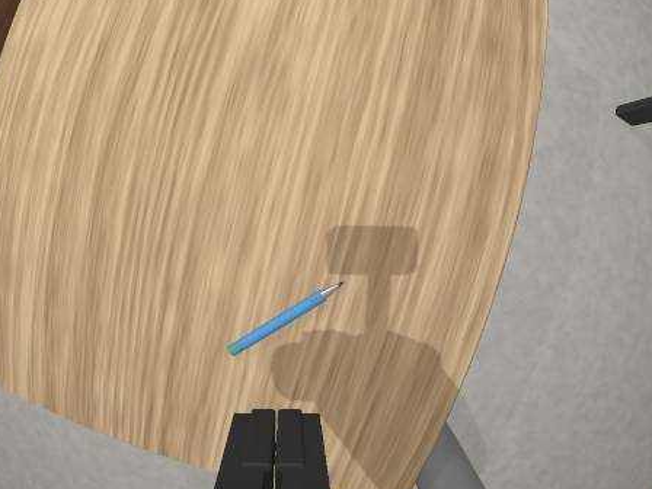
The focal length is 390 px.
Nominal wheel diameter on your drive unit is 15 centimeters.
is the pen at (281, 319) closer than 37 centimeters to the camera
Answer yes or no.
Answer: yes
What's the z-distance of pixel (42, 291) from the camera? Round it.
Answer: around 32 centimeters
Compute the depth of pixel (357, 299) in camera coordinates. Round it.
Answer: around 33 centimeters
